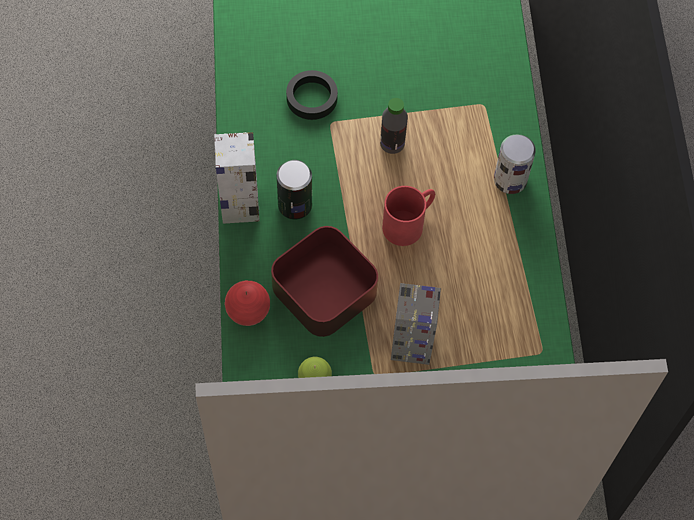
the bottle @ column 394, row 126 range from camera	2.61 metres.
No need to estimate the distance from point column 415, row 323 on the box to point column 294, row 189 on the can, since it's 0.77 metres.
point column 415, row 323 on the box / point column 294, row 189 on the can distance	0.77 metres.
